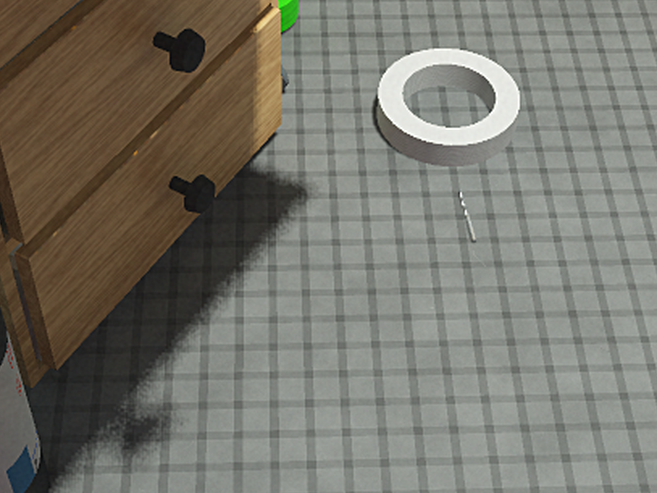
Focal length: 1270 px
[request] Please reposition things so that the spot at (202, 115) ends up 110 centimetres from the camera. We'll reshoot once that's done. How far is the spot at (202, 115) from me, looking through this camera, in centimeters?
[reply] approximately 89.6 centimetres
